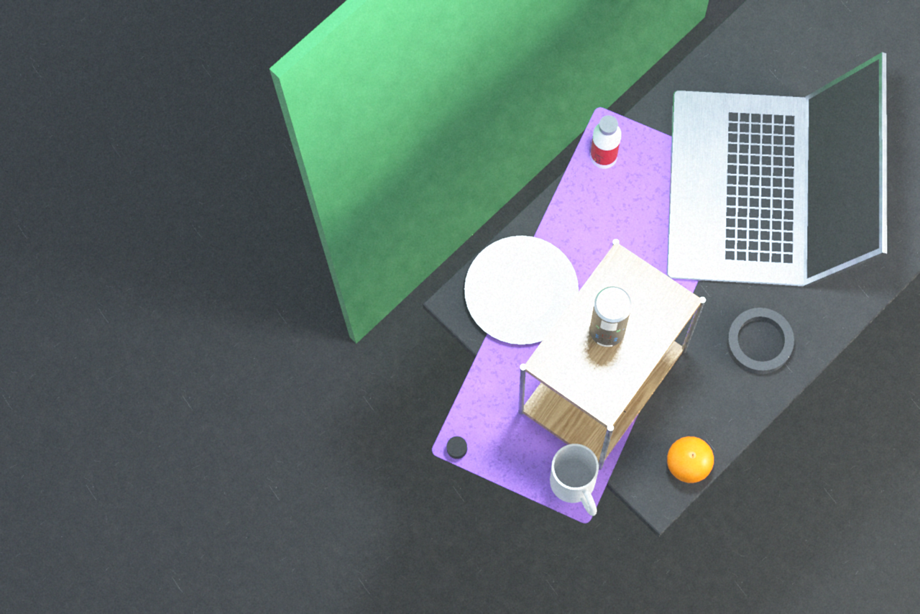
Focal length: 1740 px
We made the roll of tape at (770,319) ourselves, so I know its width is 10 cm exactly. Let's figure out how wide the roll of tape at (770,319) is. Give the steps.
Real size = 10.0 cm (given)
There's nothing to calculate: the width is 10.0 cm.
